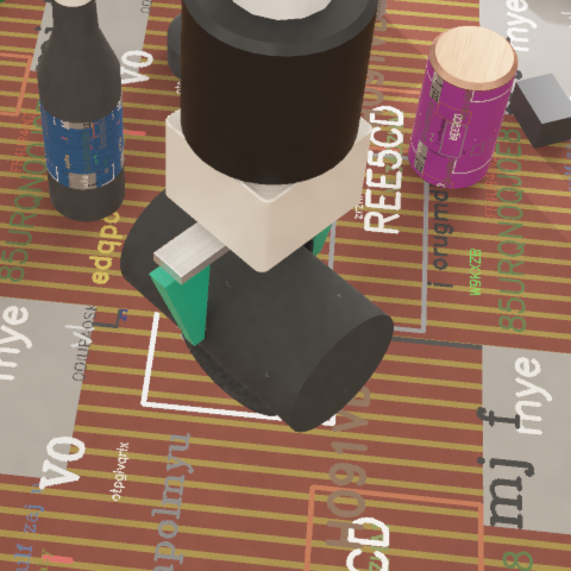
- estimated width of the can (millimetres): 64
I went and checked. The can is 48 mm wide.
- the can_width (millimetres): 48
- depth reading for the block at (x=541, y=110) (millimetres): 865
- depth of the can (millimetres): 796
